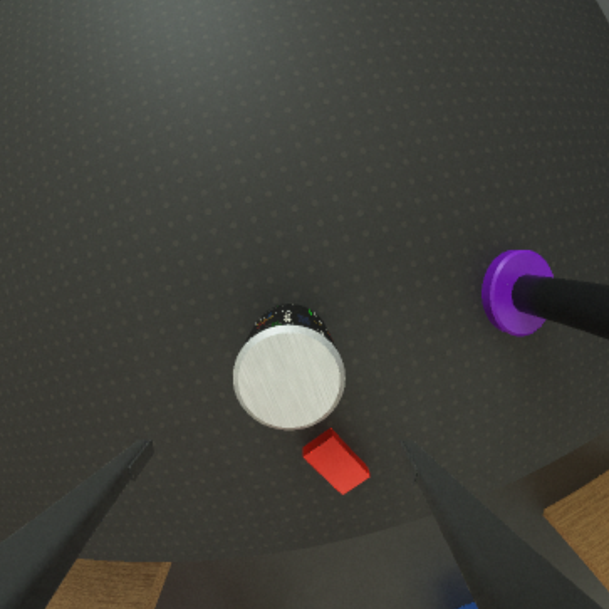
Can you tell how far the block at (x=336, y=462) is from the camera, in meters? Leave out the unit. 0.329
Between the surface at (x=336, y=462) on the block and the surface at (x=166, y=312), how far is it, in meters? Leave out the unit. 0.224
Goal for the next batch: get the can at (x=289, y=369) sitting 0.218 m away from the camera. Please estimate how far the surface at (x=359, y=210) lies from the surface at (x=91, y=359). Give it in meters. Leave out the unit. 0.316
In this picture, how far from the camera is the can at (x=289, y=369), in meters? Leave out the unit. 0.221
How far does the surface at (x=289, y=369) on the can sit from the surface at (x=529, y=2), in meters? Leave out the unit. 0.557
